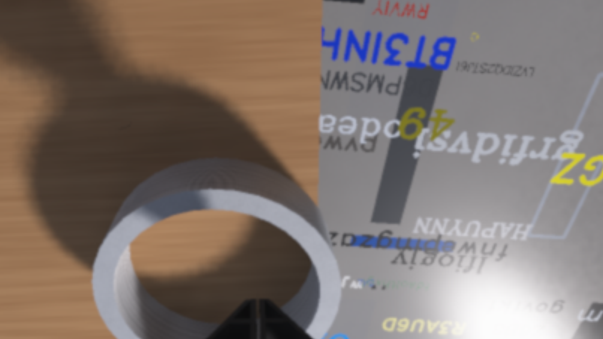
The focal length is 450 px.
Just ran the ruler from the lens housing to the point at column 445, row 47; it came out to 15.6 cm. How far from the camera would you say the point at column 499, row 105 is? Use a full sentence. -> The distance between the lens and the point at column 499, row 105 is 16.7 cm.
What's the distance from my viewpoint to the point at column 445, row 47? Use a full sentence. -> The distance from the camera to the point at column 445, row 47 is 15.6 cm.
